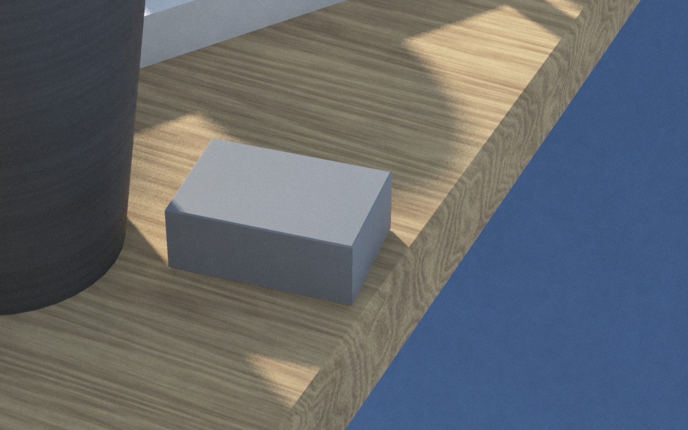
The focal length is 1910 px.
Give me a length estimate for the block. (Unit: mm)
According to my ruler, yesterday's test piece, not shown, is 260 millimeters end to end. 56 millimeters.
